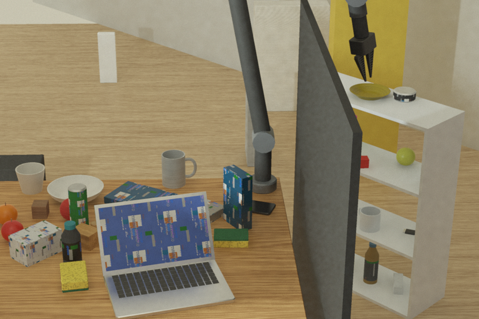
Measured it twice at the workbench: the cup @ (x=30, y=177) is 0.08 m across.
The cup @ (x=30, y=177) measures 0.08 m across.
